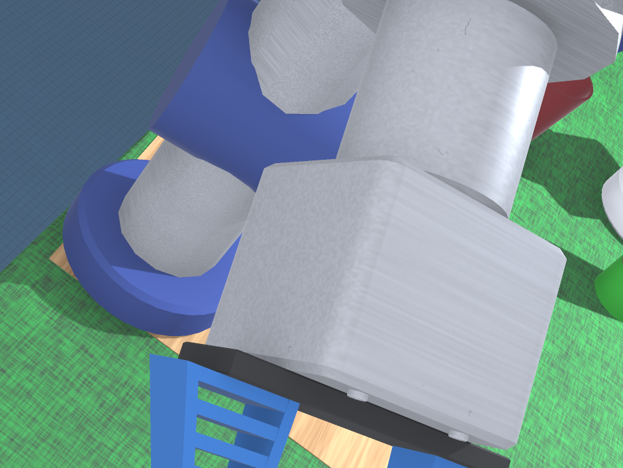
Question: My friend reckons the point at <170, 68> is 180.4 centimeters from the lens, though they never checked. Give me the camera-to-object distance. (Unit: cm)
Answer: 250.2

